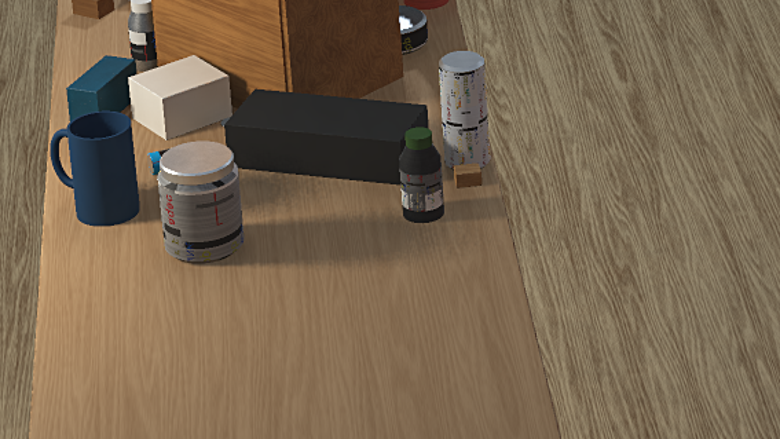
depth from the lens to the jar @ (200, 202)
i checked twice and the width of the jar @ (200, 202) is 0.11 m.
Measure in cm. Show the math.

True span ≈ 11.0 cm, as given
Opposite edges: (161, 205), (239, 198)
Apparent span = √((239 − 161)² + (205 − 198)²) = 78 px
Focal length ≈ 3010 px
Distance = focal length × true span / apparent span = 3010 × 11.0 / 78 = 424.5 cm
